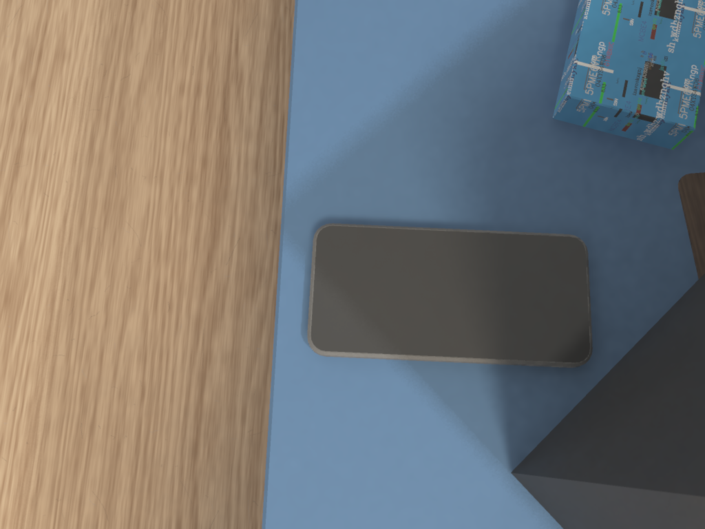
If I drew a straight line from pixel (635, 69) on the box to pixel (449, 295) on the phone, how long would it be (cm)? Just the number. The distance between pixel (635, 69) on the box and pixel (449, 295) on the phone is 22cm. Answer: 22
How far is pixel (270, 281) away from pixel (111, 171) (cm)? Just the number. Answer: 40.5
